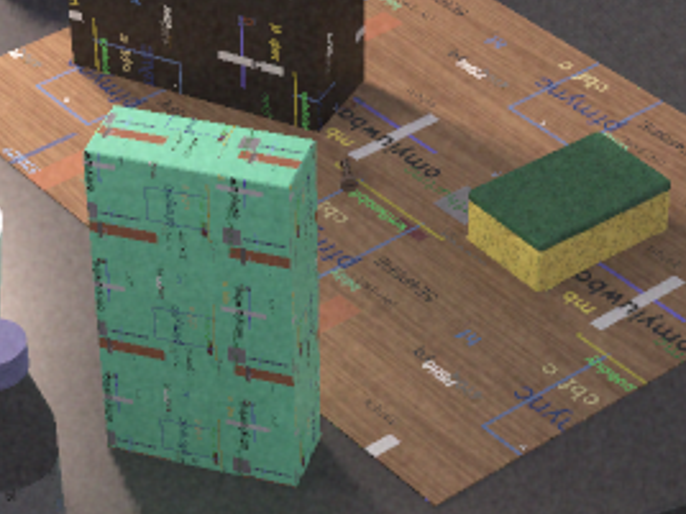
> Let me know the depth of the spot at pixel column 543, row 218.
That's 1.257 metres.
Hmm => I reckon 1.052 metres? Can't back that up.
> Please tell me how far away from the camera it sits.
1.257 metres, roughly.
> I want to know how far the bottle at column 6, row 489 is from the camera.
The bottle at column 6, row 489 sits about 1.024 metres away.
